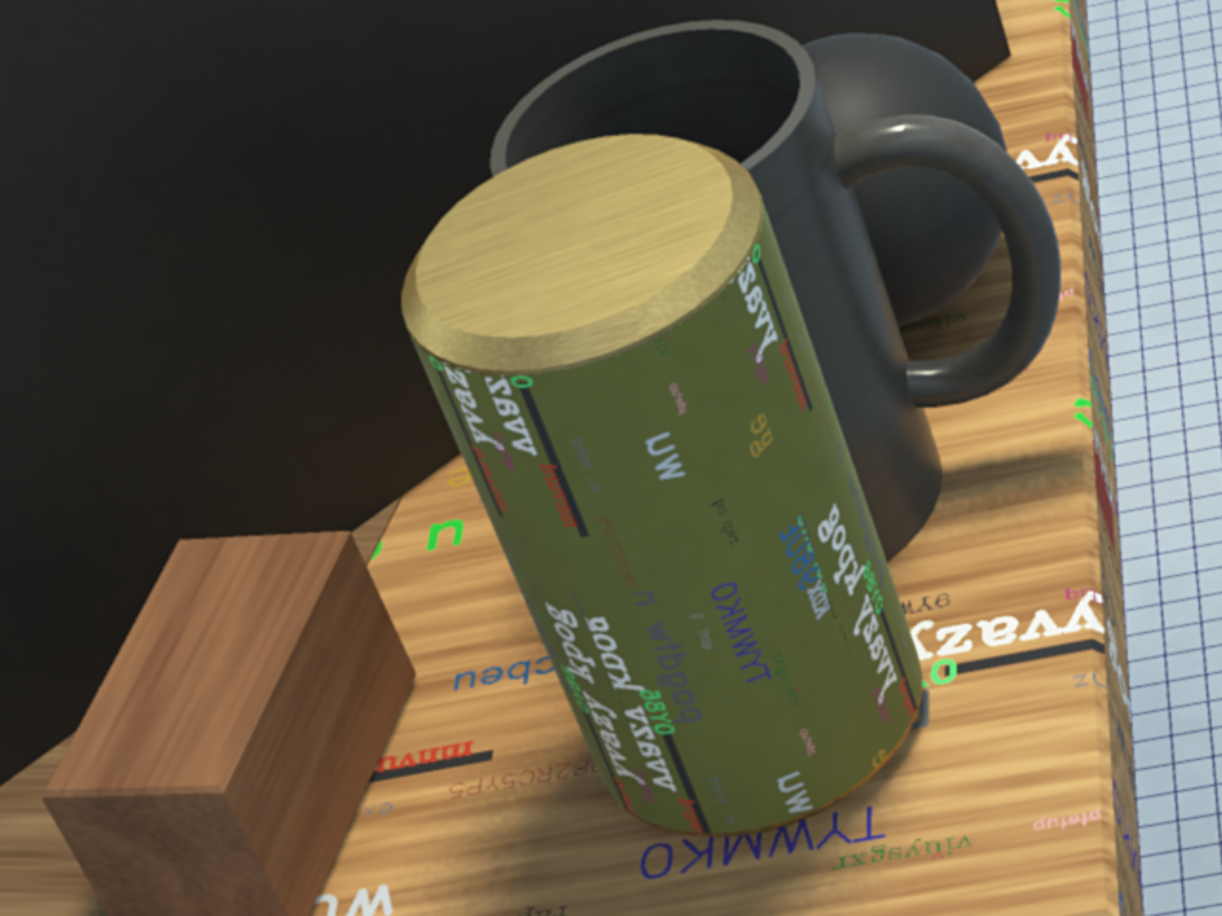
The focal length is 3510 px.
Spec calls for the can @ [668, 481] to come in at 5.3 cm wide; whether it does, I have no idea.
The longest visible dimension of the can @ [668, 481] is 13.3 cm.
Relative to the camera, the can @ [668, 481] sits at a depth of 60.6 cm.
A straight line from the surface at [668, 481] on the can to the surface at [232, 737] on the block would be 11.1 cm long.
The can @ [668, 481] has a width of 6.4 cm.
